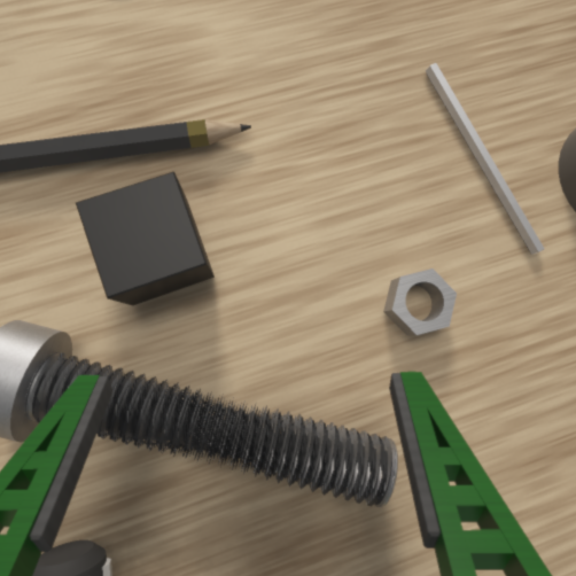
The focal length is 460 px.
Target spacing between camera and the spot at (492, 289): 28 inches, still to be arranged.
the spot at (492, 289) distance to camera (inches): 6
